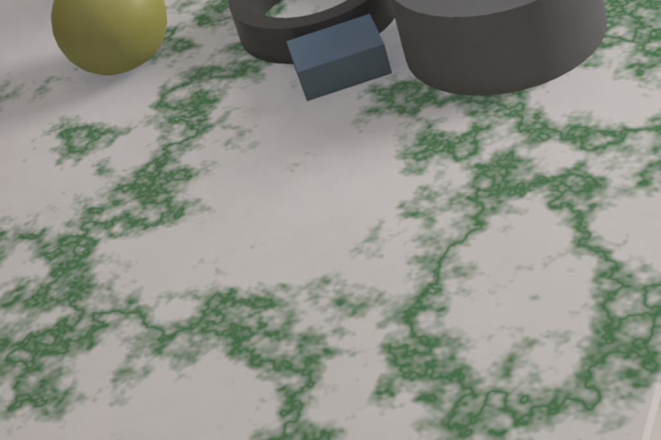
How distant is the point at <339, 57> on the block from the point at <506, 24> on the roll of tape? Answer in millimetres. 98 millimeters
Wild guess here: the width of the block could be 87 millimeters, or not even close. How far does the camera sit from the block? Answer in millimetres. 726 millimeters
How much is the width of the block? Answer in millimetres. 49 millimeters
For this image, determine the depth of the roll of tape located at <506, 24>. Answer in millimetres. 668 millimeters
